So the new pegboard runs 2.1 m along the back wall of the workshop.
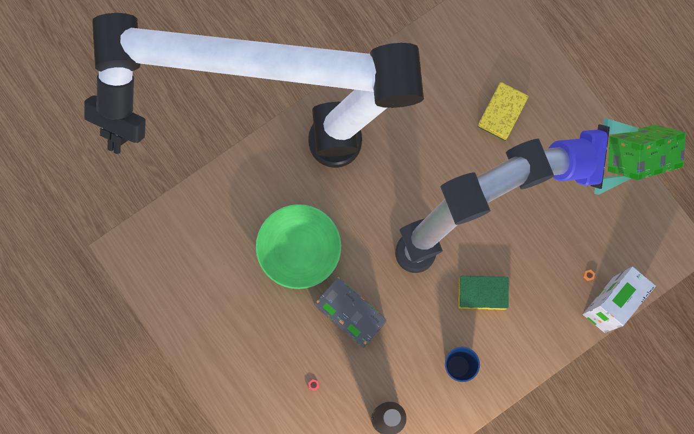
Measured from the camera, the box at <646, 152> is 2.2 m away.
